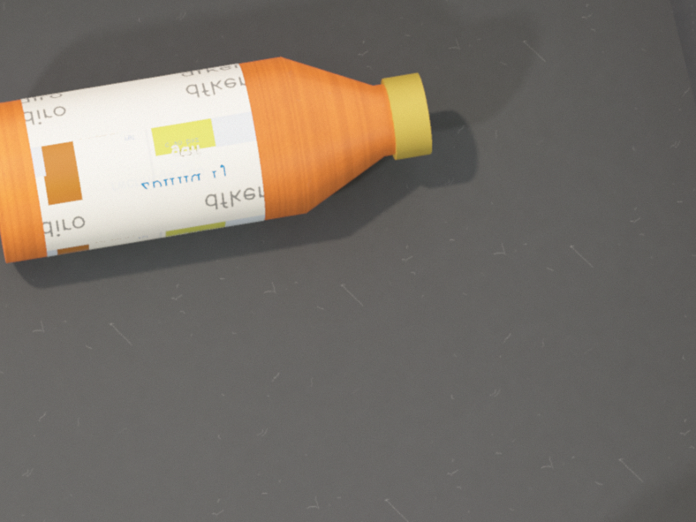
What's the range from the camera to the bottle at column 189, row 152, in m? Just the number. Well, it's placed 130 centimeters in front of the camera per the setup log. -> 1.3
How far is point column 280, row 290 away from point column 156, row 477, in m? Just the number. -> 0.07
